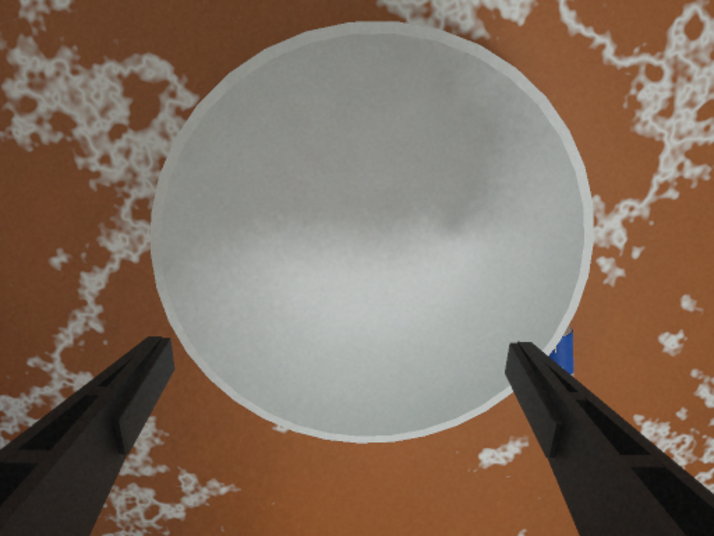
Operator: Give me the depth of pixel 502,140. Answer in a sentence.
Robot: Measured from the camera, pixel 502,140 is 0.162 m away.
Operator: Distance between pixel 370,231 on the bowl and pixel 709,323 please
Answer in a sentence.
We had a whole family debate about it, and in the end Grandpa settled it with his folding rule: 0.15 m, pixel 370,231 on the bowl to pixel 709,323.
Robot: The direct distance between pixel 370,231 on the bowl and pixel 709,323 works out to 0.15 m.
